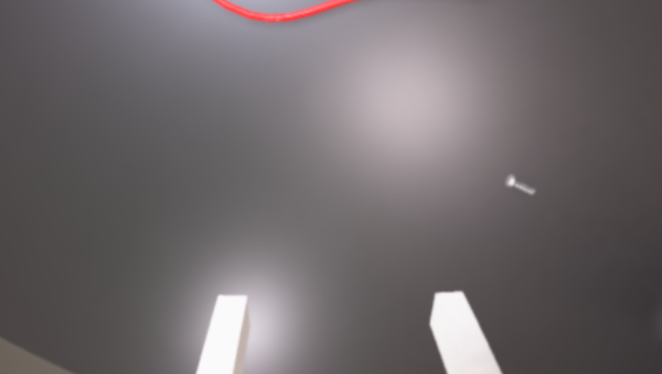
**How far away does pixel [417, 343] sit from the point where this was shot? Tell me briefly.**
42.8 centimetres from the camera.

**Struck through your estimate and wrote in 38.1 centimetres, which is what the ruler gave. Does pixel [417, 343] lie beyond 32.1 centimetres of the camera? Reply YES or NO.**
YES

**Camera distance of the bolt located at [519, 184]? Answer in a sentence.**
The camera is 32.7 centimetres from the bolt located at [519, 184].

